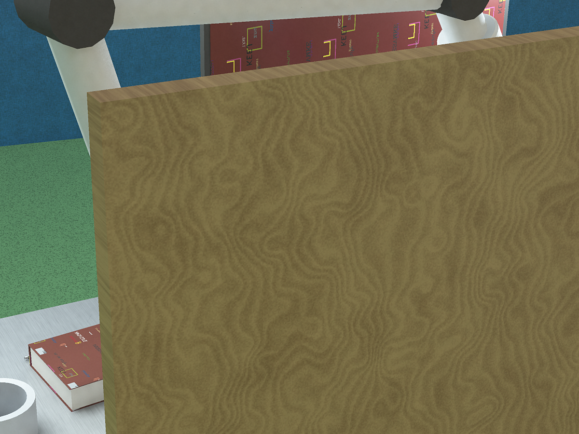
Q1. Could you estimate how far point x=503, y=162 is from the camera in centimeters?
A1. Approximately 72.7 cm

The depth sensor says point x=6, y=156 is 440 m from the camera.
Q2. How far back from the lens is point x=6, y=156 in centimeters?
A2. That 440 m doesn't fit this picture. I'd estimate 441.9 cm.

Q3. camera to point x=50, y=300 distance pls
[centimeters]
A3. Approximately 332.3 cm

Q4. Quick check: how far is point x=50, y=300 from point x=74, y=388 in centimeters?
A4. Approximately 202 cm

